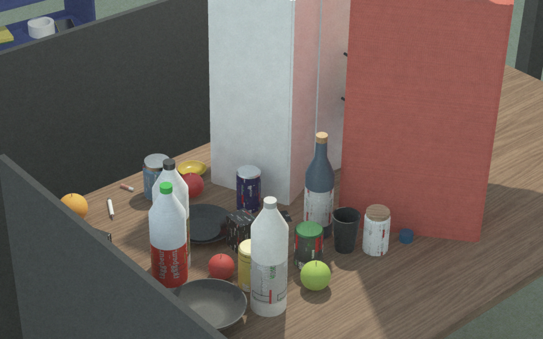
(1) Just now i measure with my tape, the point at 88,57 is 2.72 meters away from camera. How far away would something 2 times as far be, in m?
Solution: 5.44
